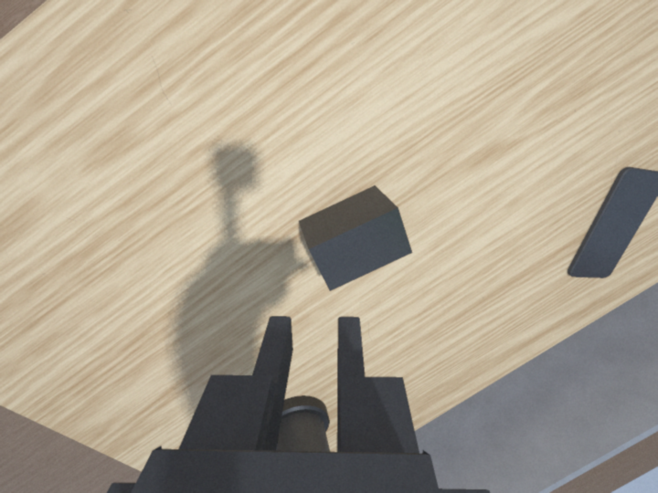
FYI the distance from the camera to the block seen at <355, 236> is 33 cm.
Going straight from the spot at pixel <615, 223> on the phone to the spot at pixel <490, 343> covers 23.2 cm.
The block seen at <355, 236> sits 33 cm from the camera.
